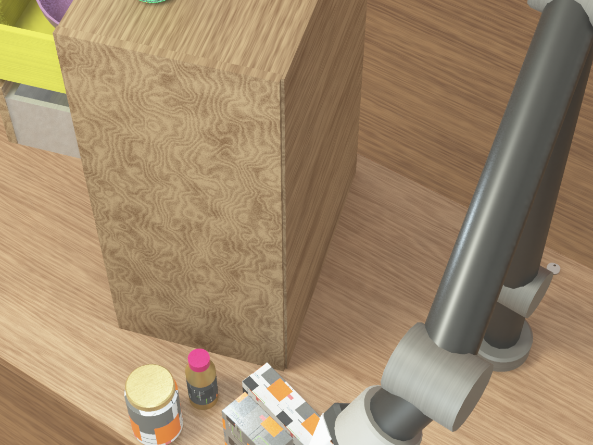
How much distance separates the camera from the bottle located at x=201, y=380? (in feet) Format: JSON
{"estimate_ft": 5.2}
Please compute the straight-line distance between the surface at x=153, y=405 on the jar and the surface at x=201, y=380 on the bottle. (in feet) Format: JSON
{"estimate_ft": 0.3}
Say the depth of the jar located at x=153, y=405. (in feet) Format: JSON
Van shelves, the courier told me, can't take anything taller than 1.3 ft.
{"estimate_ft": 5}
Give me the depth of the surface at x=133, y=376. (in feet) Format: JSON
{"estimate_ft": 5.1}
